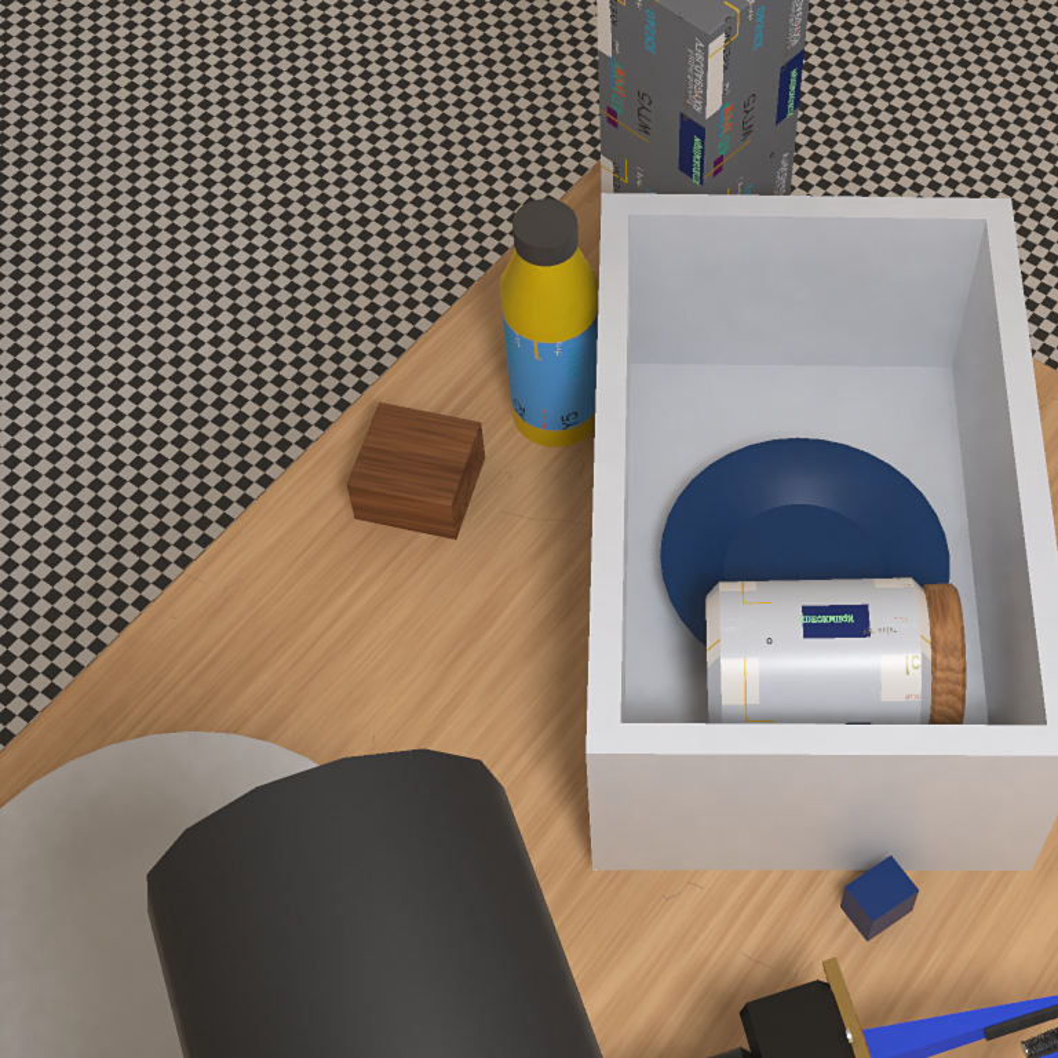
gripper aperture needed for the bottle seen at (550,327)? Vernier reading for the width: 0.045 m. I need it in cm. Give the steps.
Physical span = 4.5 cm (given)
Answer: 4.5 cm
